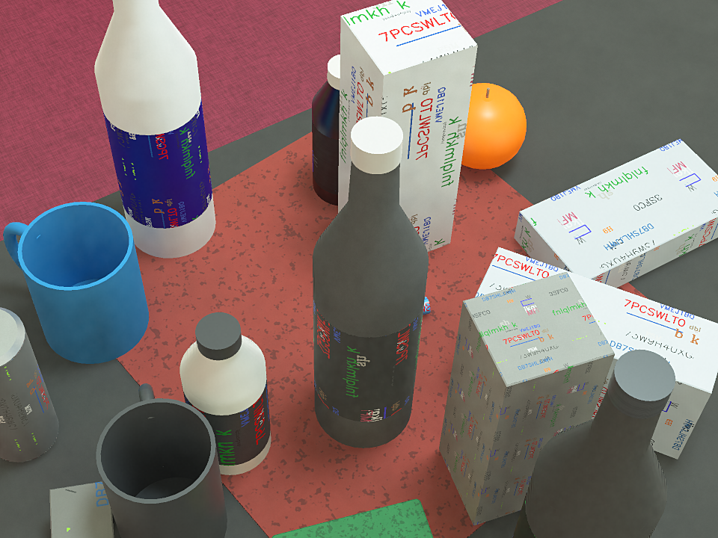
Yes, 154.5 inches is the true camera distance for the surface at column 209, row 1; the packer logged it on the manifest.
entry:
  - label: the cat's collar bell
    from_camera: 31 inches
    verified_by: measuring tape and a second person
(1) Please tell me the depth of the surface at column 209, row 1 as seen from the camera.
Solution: 154.5 inches.
